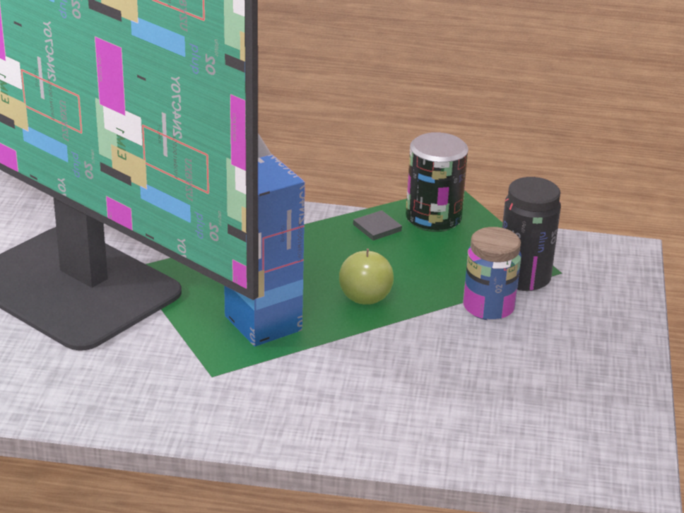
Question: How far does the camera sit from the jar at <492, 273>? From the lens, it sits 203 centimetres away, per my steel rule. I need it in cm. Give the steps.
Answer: Depth = 203.0 cm (given)
No estimate is needed, so the answer is 203.0 cm.
